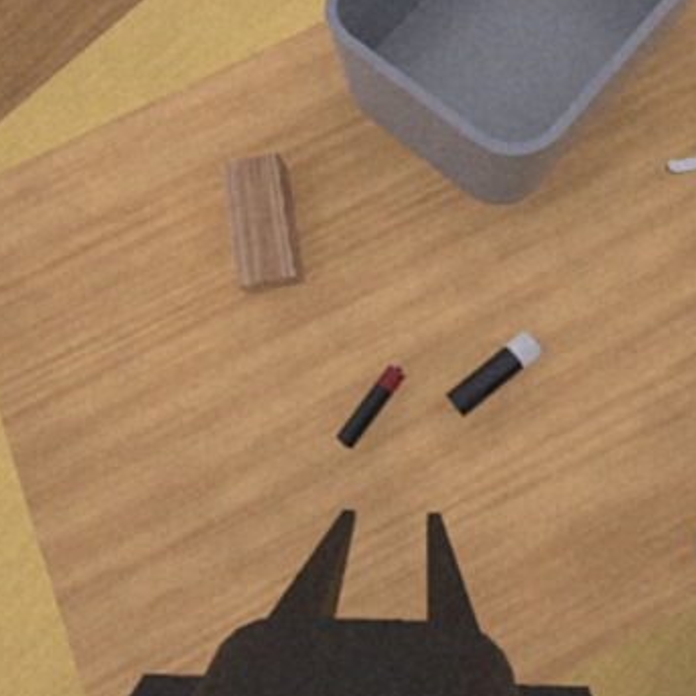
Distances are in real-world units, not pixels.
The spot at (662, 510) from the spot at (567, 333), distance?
9.3 cm
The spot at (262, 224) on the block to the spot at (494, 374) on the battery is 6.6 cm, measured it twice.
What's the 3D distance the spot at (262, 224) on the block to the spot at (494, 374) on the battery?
6.6 cm
